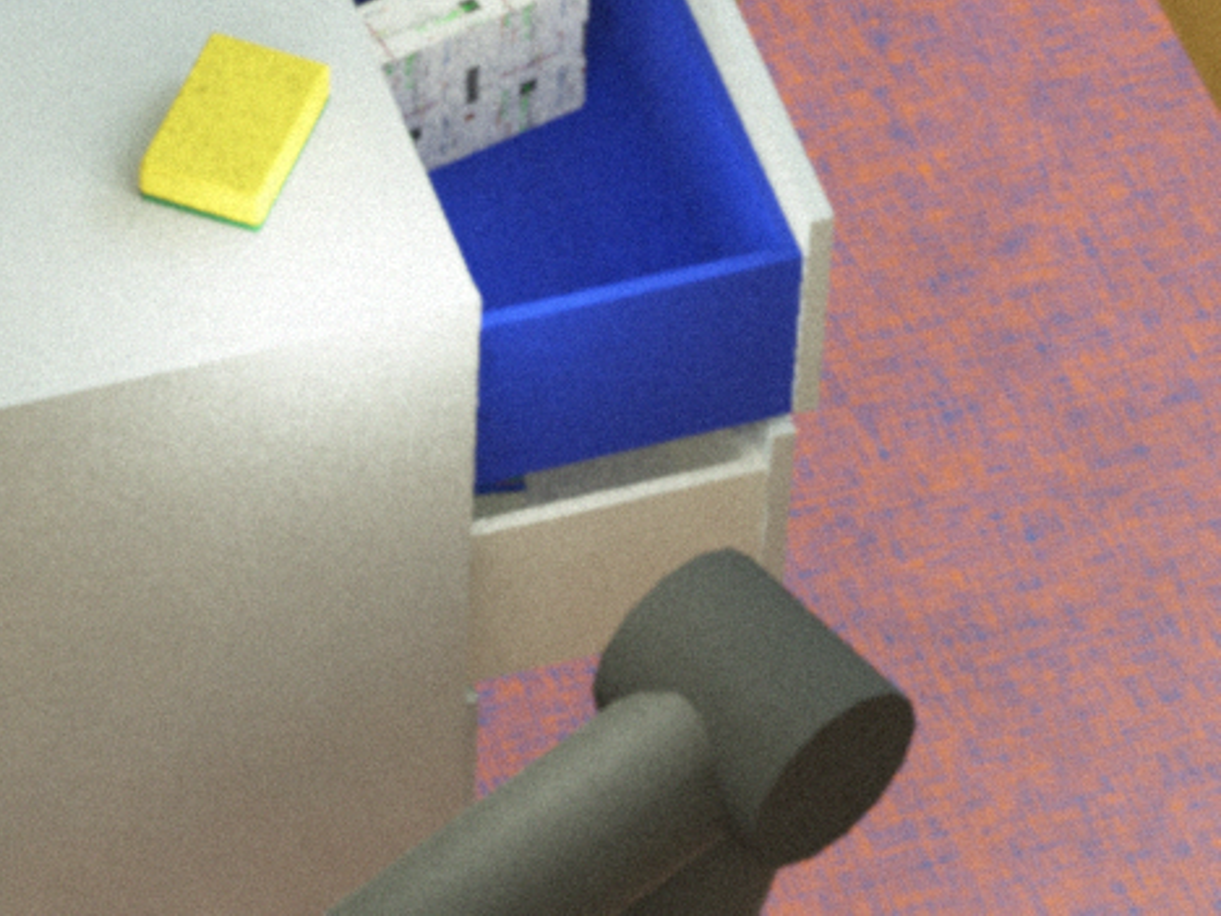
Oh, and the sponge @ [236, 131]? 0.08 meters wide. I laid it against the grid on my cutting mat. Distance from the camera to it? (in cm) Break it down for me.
True span ≈ 8.0 cm, as given
Edge pixels: (175, 101), (293, 163)
Span in pixels = sqrt((293 - 175)^2 + (163 - 101)^2) = 133 px
Focal length ≈ 7820 px
Distance from the camera = focal length * true span / span in pixels = 7820 * 8.0 / 133 = 470.4 cm
